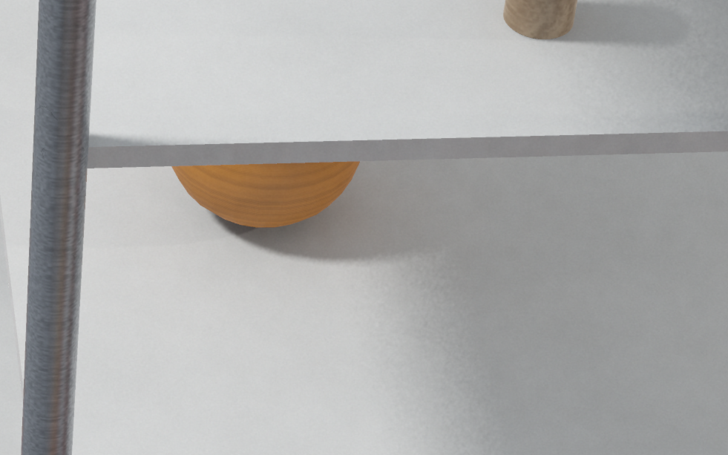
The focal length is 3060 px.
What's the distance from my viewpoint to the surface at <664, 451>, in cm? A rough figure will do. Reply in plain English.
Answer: Maybe 88 centimetres.
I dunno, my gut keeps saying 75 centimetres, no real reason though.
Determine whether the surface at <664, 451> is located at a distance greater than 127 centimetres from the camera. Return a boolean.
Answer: false
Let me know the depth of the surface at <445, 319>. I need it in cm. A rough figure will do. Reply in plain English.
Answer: The depth is 91 centimetres.
